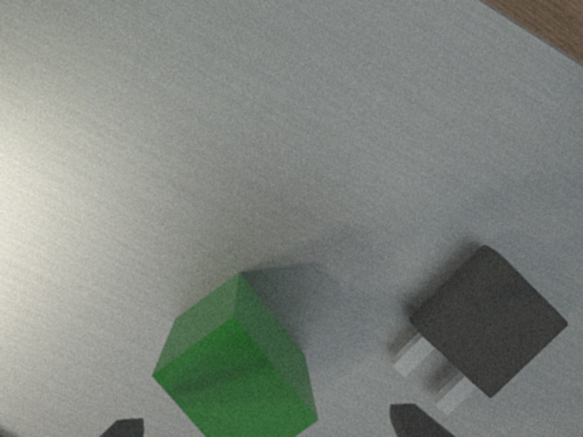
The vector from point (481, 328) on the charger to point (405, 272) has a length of 31 millimeters.
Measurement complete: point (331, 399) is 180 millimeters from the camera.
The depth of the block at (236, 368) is 133 millimeters.
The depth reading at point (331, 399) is 180 millimeters.
